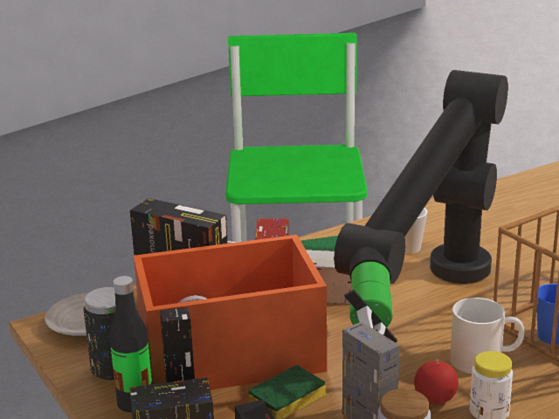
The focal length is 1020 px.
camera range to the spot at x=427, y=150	6 feet
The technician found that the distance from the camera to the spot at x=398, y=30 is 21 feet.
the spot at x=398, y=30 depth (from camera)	21 feet
